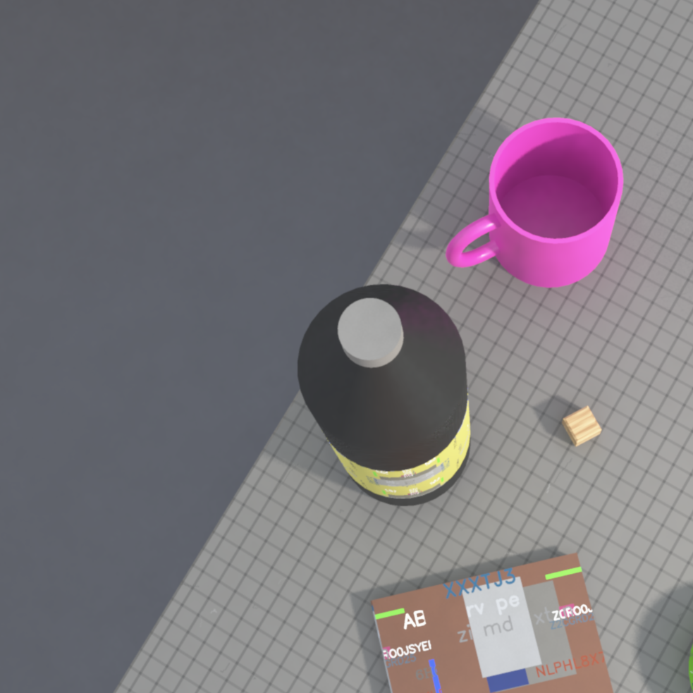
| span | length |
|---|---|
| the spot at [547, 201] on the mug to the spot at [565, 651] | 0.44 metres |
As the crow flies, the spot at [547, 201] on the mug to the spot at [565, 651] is 0.44 metres.
